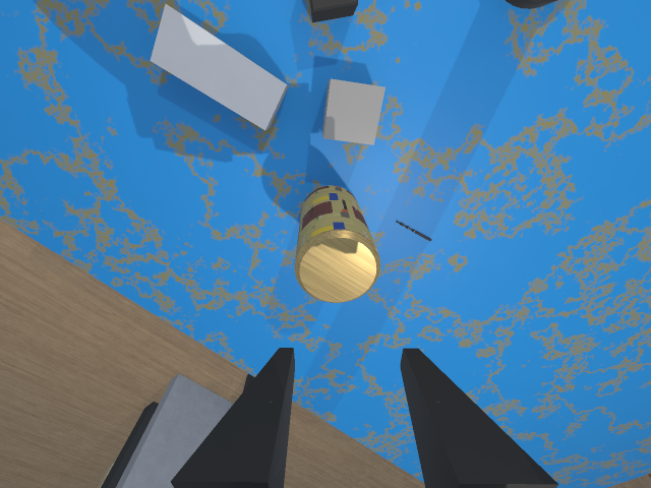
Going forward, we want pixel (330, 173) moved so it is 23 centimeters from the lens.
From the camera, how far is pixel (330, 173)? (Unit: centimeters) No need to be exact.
29 centimeters
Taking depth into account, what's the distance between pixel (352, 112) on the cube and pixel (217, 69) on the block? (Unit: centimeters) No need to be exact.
12 centimeters
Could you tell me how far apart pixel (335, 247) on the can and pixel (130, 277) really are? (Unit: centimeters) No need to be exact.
30 centimeters
